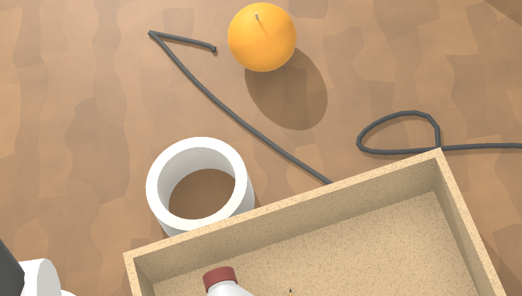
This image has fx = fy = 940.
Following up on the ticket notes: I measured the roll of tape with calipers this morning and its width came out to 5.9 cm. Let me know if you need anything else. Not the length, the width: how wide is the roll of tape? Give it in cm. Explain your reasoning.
True span ≈ 5.9 cm (your figure)
No estimate is needed, so the answer is 5.9 cm.
